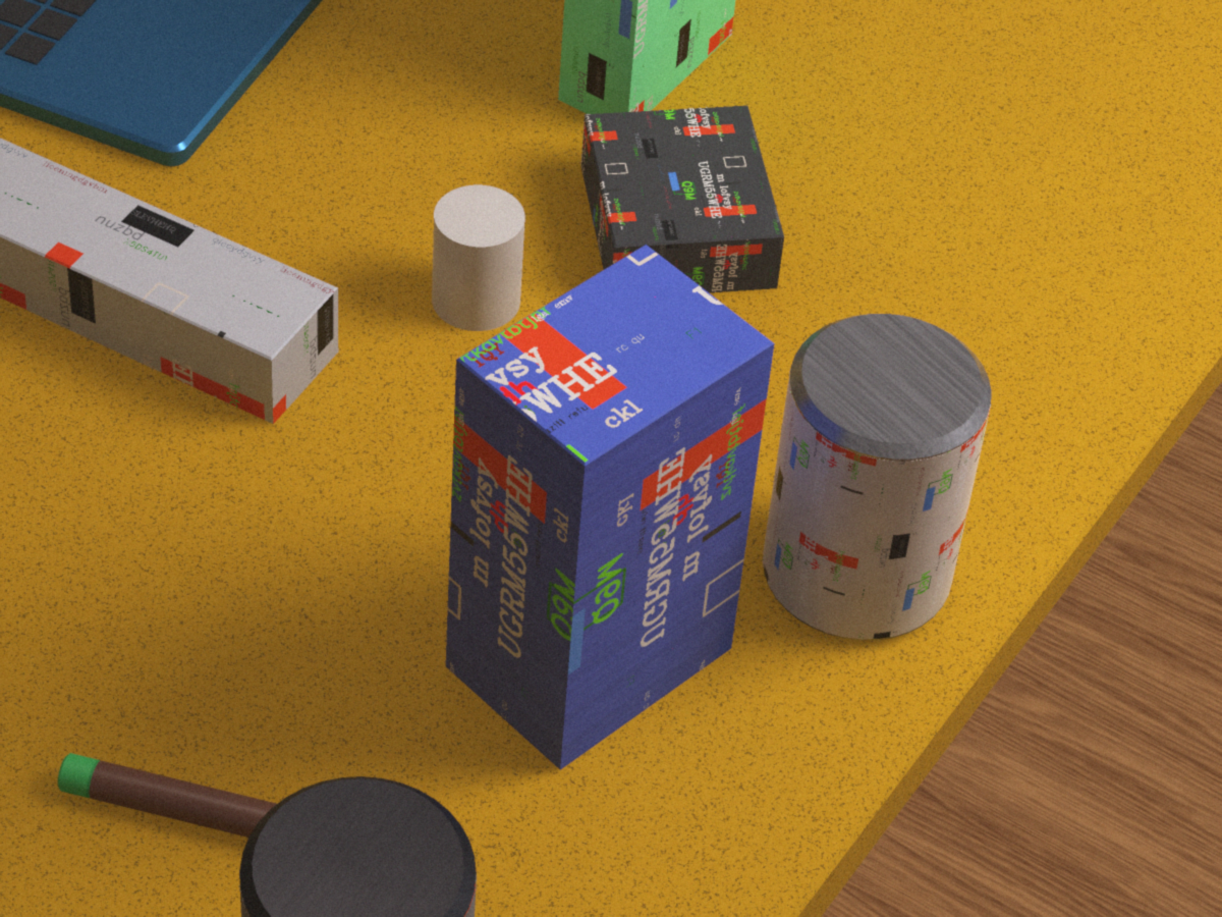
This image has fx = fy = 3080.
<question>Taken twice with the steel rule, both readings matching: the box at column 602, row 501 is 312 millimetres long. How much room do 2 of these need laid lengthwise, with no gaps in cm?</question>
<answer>62.4 cm</answer>
